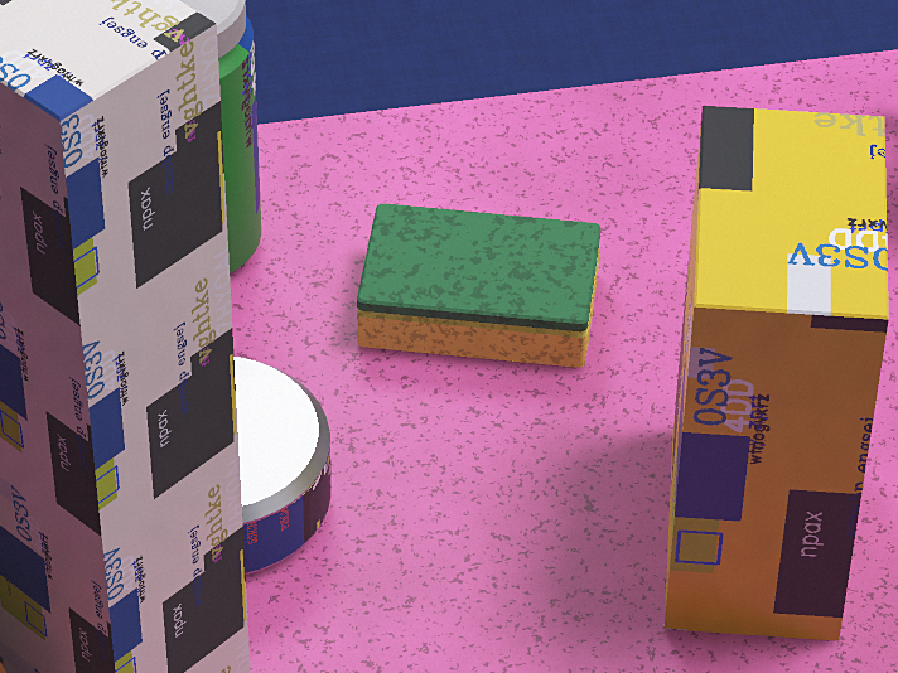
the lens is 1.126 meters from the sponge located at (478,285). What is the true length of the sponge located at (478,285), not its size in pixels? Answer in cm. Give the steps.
Depth ≈ 112.6 cm (from the question)
Edge pixels: (362, 273), (594, 296)
Size in pixels = √((594 − 362)² + (296 − 273)²) = 233 px
Focal length ≈ 3190 px
Actual size = depth × size in pixels / focal length = 112.6 × 233 / 3190 = 8.2 cm
